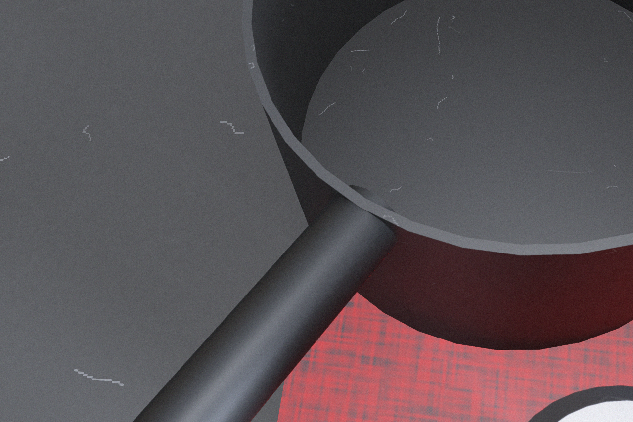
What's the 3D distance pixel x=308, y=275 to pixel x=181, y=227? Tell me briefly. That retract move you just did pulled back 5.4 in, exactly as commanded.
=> Looks like 5.2 in.
